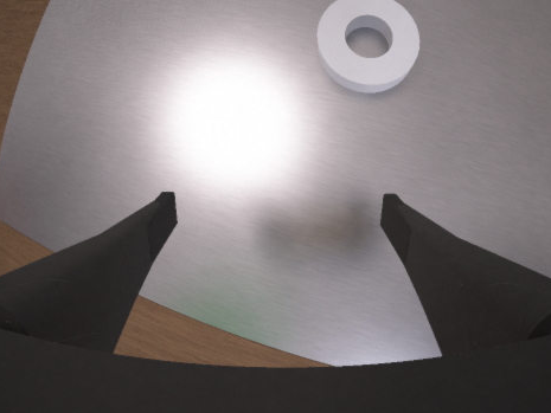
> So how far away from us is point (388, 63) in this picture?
21 centimeters.
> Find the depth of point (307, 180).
24 centimeters.
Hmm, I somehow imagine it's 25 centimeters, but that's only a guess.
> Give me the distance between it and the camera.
24 centimeters.
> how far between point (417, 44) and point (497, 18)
8.5 centimeters.
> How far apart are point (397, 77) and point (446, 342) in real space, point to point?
17.3 centimeters.
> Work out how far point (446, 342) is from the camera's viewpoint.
8.7 centimeters.
